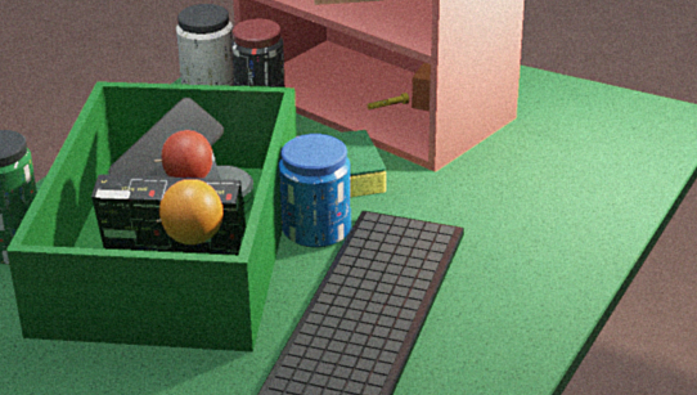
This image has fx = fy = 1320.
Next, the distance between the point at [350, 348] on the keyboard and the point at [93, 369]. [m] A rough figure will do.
Close to 0.3m.
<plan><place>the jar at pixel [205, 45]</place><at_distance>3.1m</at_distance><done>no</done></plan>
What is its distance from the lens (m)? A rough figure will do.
That's 1.8m.
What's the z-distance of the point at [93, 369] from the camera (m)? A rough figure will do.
Roughly 1.4m from the viewpoint.
